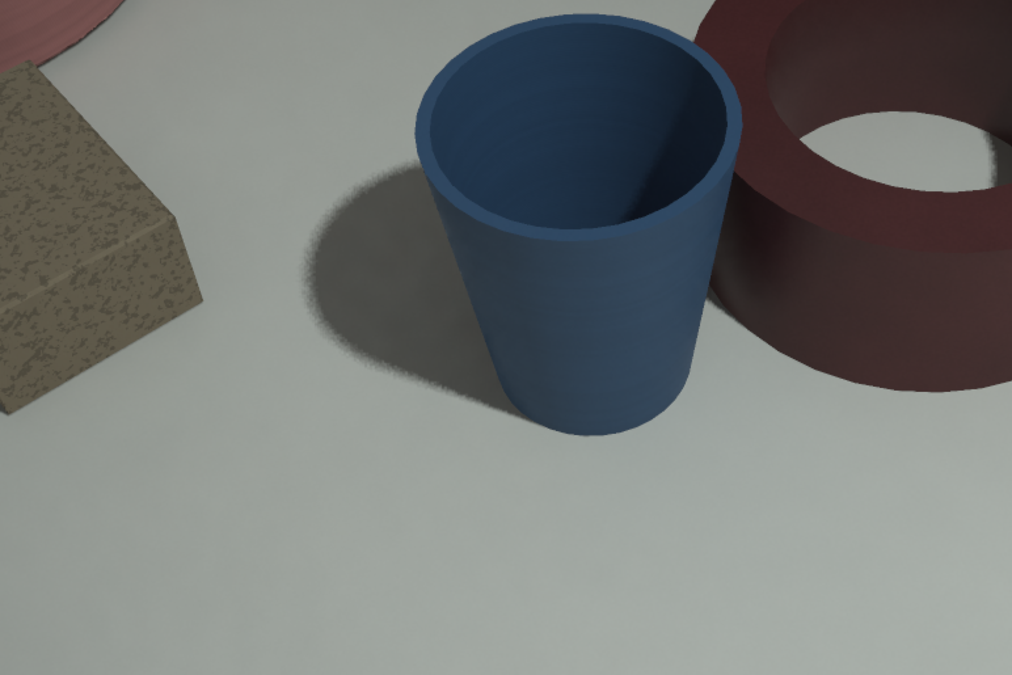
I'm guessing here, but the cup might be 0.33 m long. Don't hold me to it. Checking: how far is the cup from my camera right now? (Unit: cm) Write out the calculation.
Actual size ≈ 9.1 cm
Edge pixels: (539, 18), (676, 398)
Apparent size = √((676 - 539)² + (398 - 18)²) = 404 px
Focal length ≈ 1650 px
Distance = focal length × actual size / apparent size = 1650 × 9.1 / 404 = 37.2 cm
